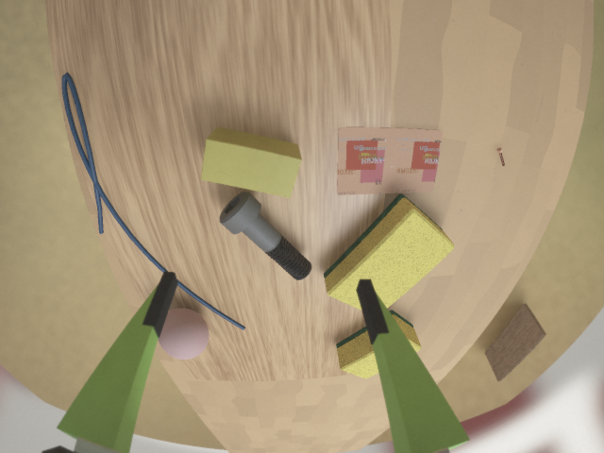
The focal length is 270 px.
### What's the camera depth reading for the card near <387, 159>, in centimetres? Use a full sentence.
The camera is separated from the card near <387, 159> by 20 centimeters.

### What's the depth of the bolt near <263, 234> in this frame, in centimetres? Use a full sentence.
The camera is separated from the bolt near <263, 234> by 20 centimeters.

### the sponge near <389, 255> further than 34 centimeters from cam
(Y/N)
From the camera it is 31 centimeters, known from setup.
N

